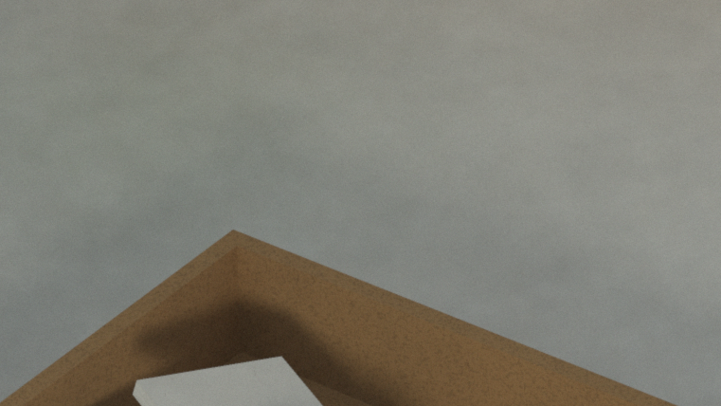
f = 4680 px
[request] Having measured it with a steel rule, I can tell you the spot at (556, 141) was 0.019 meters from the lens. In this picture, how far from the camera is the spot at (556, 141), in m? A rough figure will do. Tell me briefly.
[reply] Roughly 2.8 meters. The 0.019 meters figure must have the wrong number or unit.
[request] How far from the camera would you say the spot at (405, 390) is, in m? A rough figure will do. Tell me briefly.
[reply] Close to 2.6 meters.
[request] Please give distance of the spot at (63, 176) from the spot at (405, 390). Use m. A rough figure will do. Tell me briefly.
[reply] My estimate is 0.3 meters.
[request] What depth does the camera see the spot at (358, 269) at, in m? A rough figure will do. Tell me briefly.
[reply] Depth: 2.7 meters.
